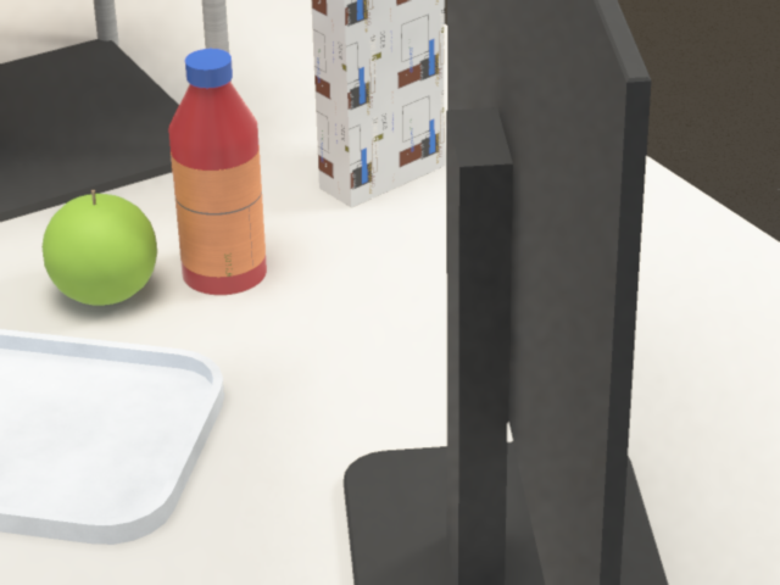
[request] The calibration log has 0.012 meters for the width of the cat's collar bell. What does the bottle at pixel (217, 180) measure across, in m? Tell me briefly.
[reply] Approximately 0.06 meters.
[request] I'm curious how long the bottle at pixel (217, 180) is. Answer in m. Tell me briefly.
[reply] About 0.17 meters, I think.
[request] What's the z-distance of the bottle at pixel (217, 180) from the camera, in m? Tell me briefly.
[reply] Around 1.29 meters.
